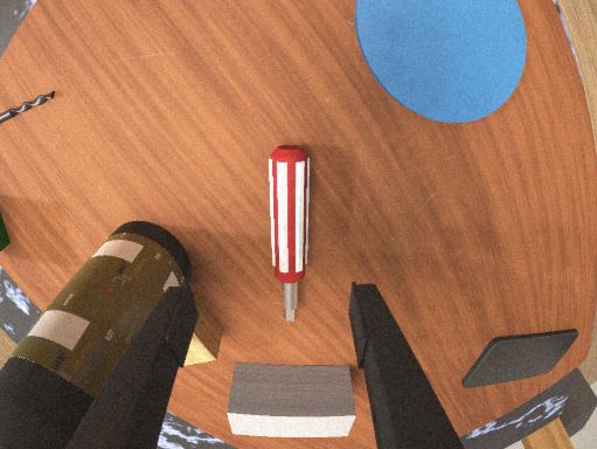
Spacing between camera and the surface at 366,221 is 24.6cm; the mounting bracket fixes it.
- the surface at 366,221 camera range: 24.6cm.
